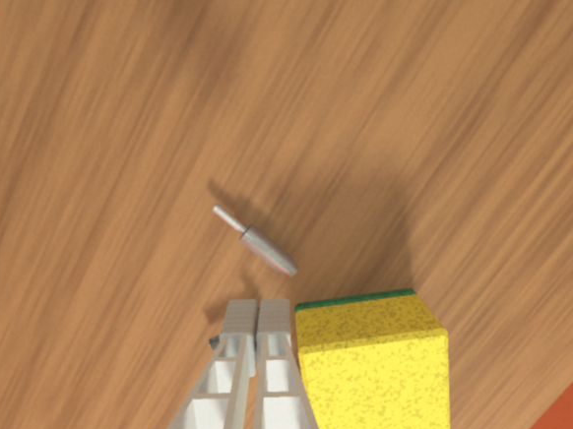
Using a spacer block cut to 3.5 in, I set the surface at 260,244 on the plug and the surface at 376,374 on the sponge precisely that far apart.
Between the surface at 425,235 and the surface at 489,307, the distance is 2.6 in.
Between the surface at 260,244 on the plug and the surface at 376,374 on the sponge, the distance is 3.5 in.
